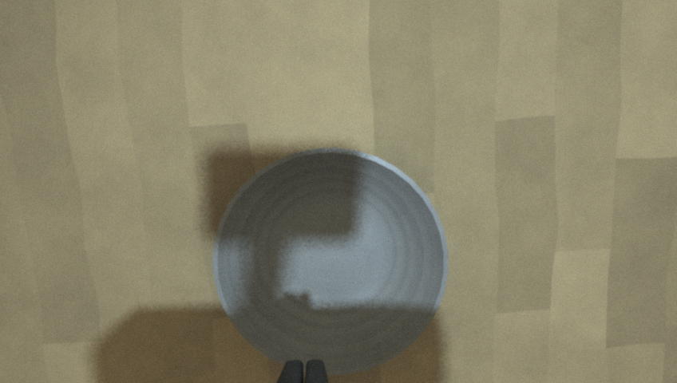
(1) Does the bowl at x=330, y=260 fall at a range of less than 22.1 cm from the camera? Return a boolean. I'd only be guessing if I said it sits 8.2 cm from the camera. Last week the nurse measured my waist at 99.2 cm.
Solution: false
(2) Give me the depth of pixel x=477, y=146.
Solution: 27 cm
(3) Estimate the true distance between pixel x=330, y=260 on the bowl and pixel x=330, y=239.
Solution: 1.5 cm
